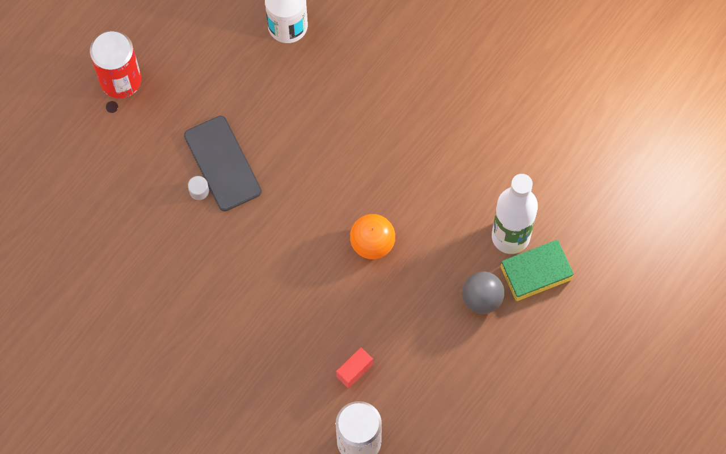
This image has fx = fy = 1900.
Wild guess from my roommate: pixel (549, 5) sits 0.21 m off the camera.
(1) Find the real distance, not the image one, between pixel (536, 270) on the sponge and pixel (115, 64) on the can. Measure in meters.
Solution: 0.72 m
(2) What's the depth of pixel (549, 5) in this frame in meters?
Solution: 3.07 m
